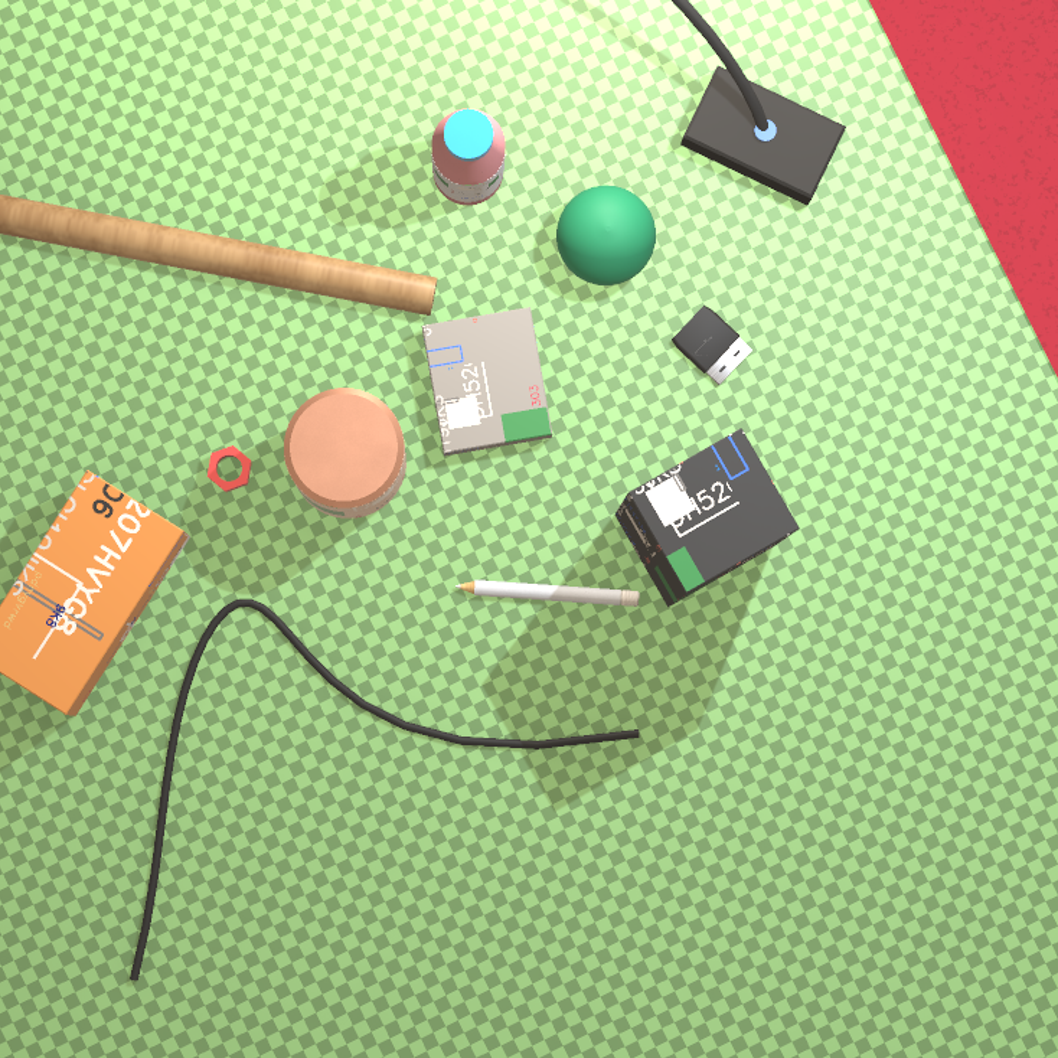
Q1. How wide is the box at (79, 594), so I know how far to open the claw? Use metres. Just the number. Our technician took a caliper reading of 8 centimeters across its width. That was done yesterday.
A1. 0.08

